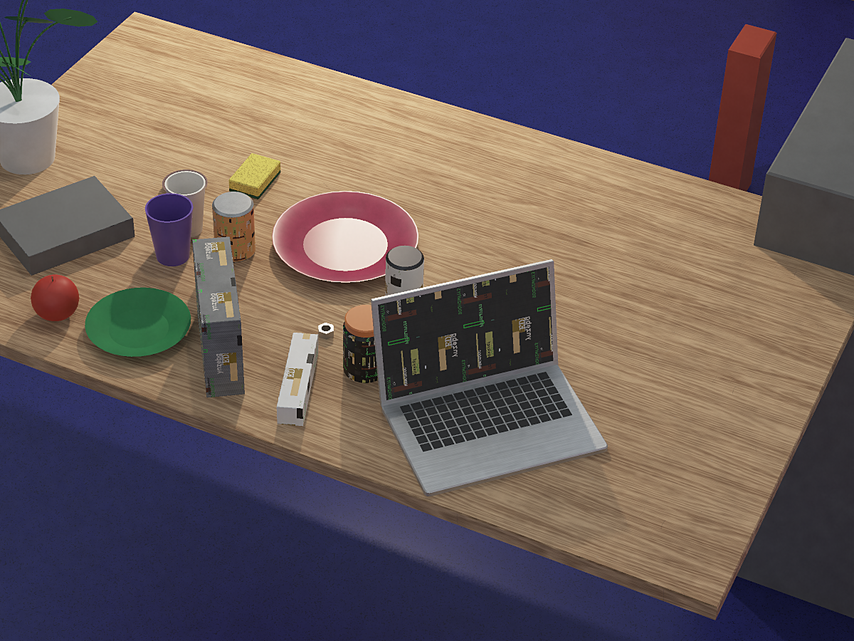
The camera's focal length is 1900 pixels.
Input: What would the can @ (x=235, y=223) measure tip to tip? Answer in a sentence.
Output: My estimate is 0.13 m.
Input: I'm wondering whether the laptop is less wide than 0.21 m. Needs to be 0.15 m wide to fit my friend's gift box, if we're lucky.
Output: nope
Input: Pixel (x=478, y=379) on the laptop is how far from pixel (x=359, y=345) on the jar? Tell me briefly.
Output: Somewhere around 0.21 m.
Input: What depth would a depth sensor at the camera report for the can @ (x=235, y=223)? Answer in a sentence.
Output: I'd estimate 3.37 m.
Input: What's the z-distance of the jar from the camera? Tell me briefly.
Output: Maybe 3.14 m.
